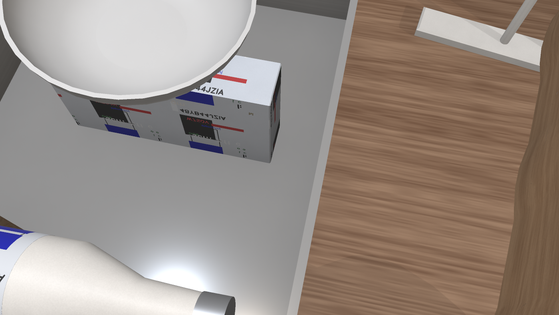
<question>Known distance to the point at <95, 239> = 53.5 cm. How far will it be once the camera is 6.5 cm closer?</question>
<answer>It works out to 47 cm.</answer>
